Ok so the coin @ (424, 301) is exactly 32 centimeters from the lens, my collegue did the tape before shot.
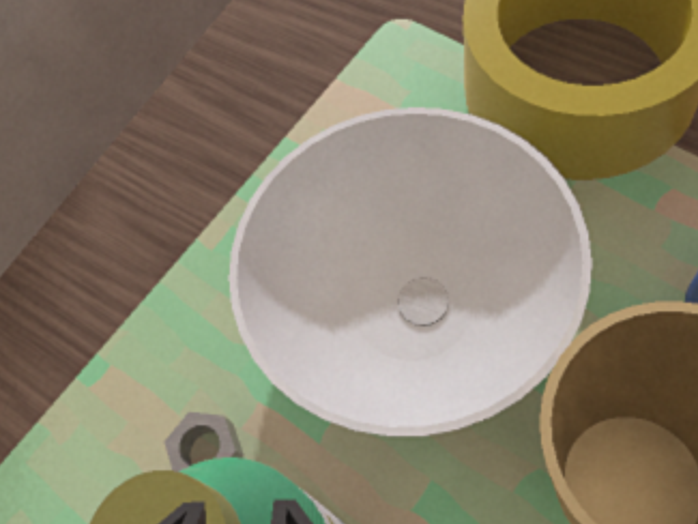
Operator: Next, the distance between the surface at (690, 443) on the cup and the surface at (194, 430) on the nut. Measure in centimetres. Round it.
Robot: 18 centimeters
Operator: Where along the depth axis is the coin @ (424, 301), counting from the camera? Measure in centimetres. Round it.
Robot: 32 centimeters
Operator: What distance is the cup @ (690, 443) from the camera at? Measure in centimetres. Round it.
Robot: 28 centimeters
